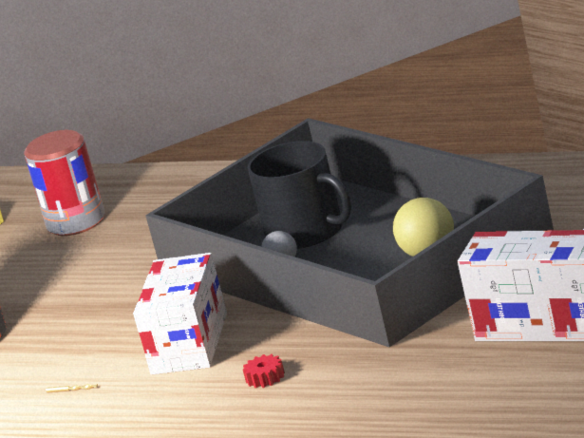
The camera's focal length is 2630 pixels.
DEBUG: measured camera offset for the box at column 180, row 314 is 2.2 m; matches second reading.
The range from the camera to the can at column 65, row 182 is 2.49 m.
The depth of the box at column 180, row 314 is 2.2 m.
